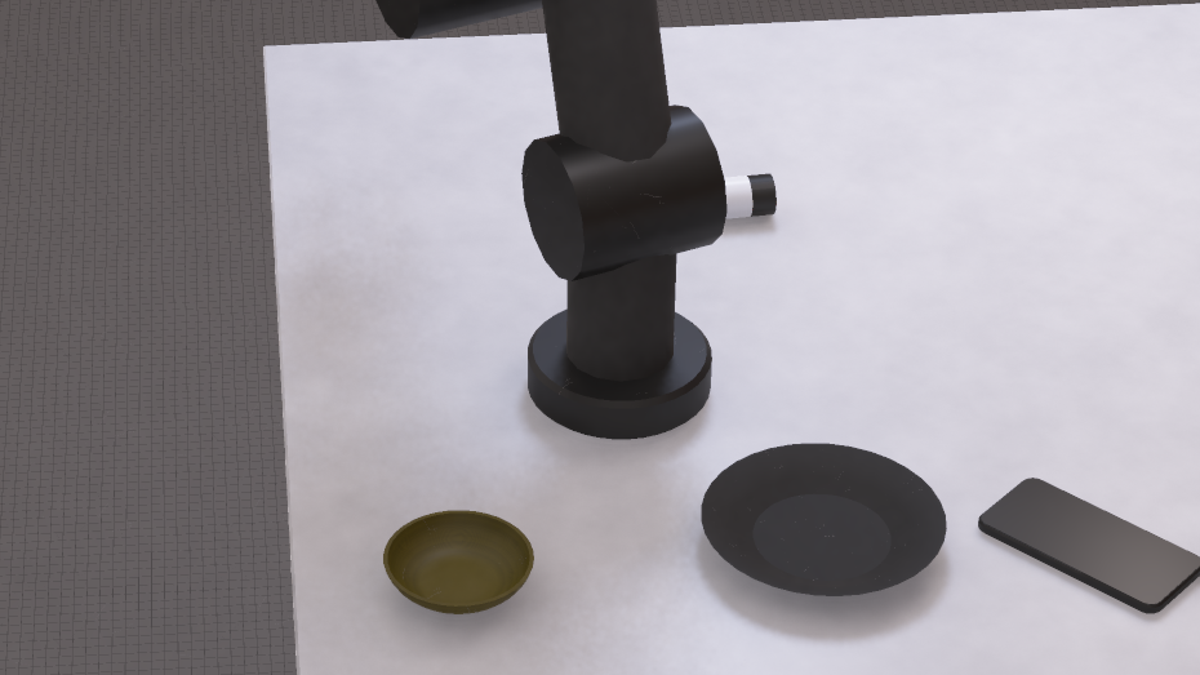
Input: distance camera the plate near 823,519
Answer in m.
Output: 2.42 meters
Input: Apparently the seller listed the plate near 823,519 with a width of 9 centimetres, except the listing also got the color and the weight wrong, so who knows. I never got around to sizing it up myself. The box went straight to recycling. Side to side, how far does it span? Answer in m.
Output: 0.17 meters
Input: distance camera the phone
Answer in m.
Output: 2.38 meters
